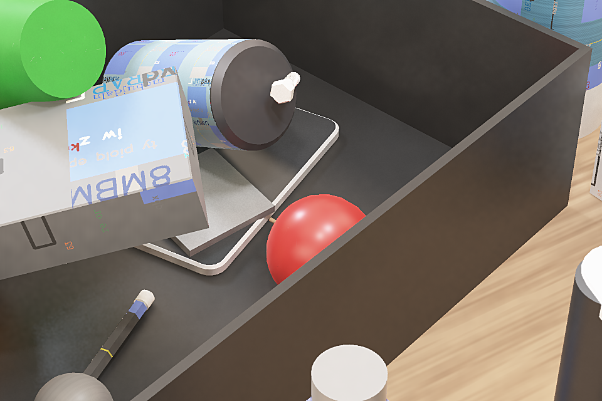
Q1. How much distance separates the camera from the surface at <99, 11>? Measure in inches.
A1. 36

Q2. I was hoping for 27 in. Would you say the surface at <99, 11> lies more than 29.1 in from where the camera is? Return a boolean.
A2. True

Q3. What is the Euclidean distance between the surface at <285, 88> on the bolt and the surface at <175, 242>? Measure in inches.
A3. 4.4

